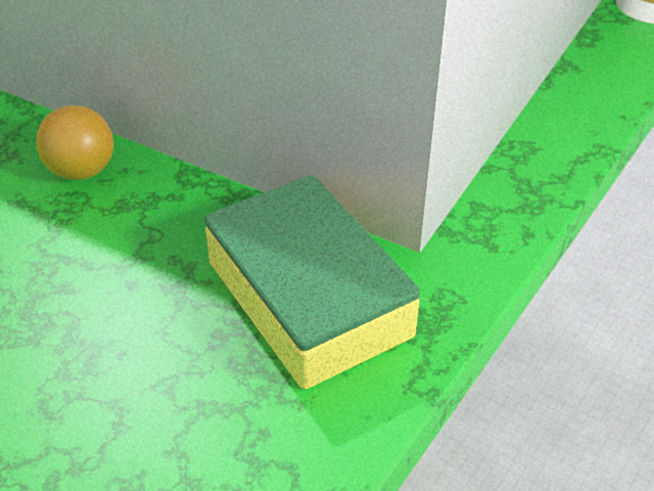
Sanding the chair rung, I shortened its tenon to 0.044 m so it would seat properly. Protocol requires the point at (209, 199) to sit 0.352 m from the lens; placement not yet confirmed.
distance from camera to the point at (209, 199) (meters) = 0.513
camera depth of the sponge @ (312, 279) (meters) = 0.42
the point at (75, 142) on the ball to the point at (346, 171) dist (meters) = 0.153
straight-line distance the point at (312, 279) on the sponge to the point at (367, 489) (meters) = 0.1
